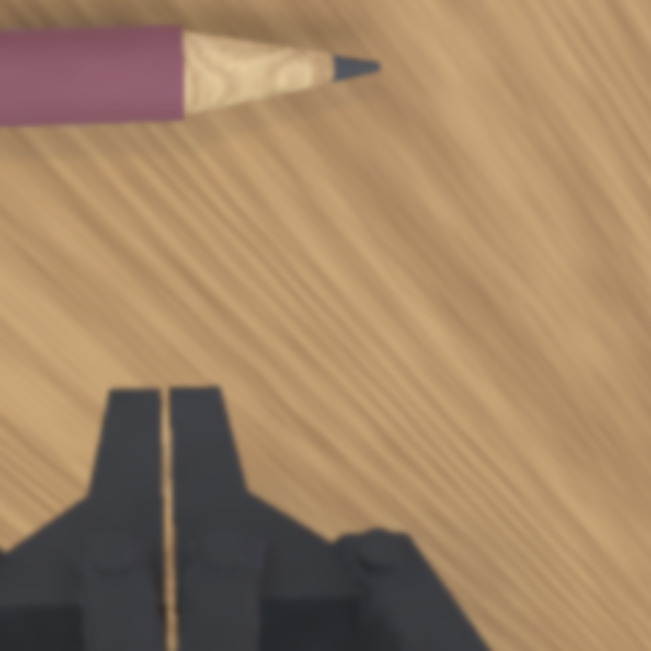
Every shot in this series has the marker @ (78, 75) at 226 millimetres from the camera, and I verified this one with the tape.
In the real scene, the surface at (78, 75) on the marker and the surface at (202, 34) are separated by 28 millimetres, point to point.
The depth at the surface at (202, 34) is 237 millimetres.
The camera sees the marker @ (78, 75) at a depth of 226 millimetres.
